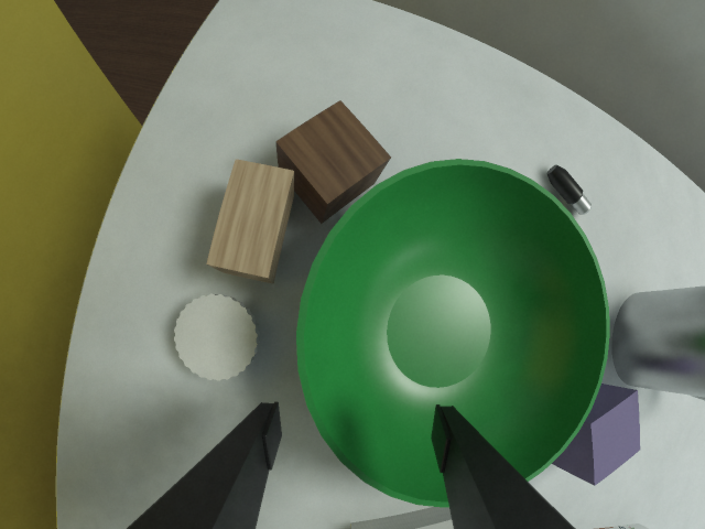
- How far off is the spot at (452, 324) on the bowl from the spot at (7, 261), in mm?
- Around 542mm, point to point.
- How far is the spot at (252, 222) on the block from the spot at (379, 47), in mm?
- approx 159mm
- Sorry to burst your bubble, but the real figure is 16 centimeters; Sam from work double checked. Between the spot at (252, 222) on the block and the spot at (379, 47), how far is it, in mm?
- Straight line: 160mm.
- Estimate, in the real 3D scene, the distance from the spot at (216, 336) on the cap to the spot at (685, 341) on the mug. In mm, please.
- Straight line: 278mm.
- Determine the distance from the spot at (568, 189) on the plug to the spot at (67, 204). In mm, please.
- It comes to 651mm.
